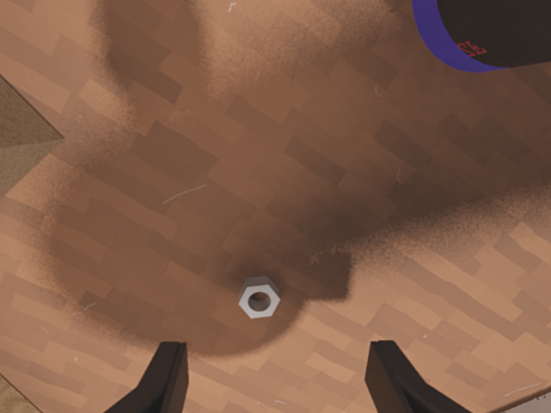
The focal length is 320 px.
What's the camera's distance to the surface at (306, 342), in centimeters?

around 16 cm

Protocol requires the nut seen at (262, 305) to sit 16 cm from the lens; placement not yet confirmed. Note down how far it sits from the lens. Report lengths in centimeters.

around 15 cm

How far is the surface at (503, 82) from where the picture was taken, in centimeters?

around 13 cm

